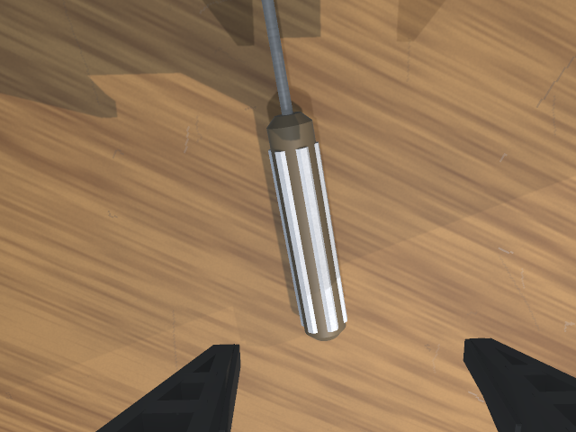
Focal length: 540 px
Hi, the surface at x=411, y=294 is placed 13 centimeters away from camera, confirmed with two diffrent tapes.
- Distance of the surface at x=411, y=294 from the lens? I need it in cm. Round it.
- 13 centimeters
